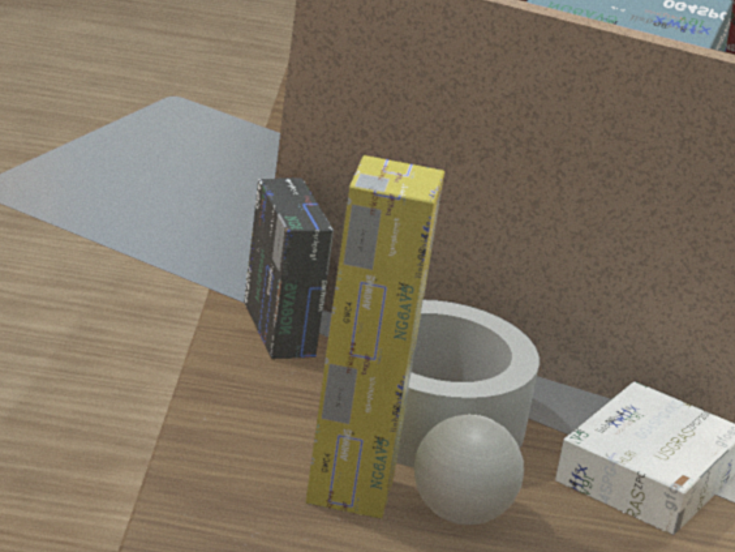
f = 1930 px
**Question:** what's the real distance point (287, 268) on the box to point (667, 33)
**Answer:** 27 centimetres

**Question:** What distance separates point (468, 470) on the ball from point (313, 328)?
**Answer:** 19 centimetres

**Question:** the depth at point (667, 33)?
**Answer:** 116 centimetres

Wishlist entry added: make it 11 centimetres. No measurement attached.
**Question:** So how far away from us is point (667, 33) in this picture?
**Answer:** 116 centimetres

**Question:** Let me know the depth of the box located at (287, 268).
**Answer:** 110 centimetres

